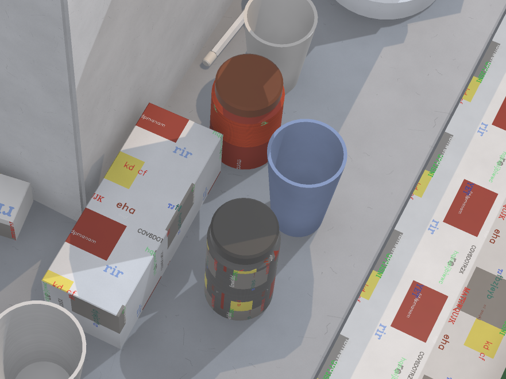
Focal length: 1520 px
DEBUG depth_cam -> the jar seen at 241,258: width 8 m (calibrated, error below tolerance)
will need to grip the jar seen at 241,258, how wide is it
It looks closer to 0.06 m, so I'd double-check that 8 m.
